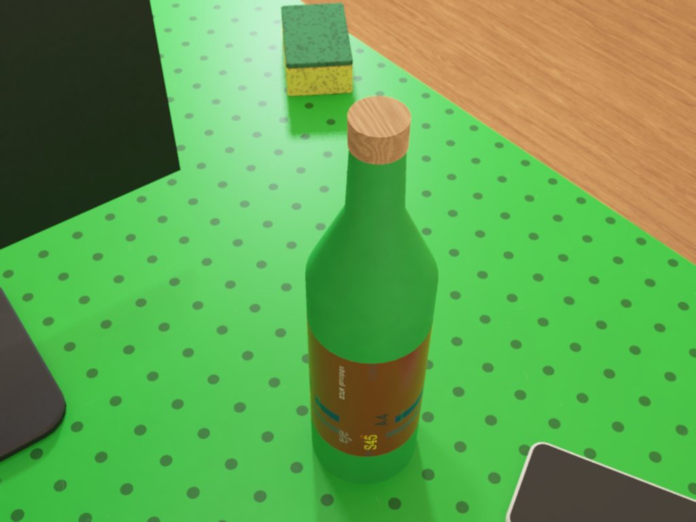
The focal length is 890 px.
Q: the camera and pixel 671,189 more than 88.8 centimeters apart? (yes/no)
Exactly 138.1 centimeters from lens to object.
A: Yes
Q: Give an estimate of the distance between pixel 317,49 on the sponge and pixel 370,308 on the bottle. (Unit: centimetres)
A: 36.8 centimeters
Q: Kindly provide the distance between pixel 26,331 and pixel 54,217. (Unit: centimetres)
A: 9.5 centimeters
